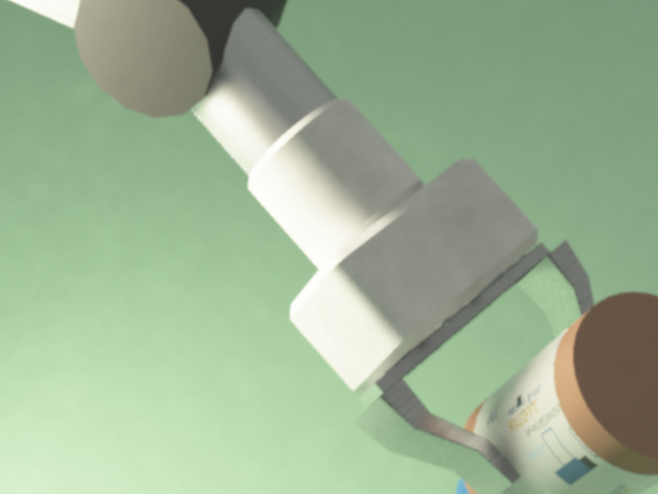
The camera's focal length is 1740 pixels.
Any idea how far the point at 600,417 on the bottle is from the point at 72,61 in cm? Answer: Around 83.8 cm.
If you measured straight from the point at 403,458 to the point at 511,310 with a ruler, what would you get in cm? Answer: Around 16.8 cm.
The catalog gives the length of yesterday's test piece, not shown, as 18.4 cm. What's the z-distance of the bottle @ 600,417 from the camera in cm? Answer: Around 60.9 cm.
